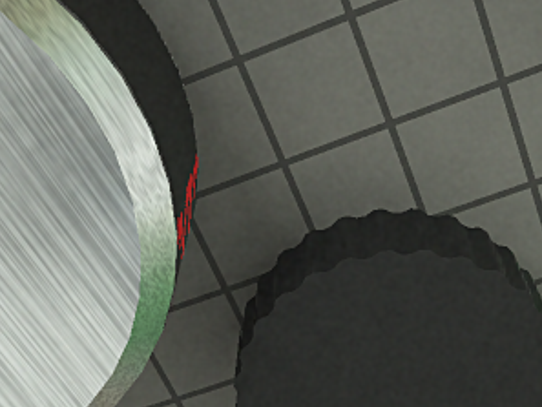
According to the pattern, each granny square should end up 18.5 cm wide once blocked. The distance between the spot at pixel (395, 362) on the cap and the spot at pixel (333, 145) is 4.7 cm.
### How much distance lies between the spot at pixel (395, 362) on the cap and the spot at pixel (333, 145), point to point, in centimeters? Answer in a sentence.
As the crow flies, the spot at pixel (395, 362) on the cap to the spot at pixel (333, 145) is 4.7 cm.

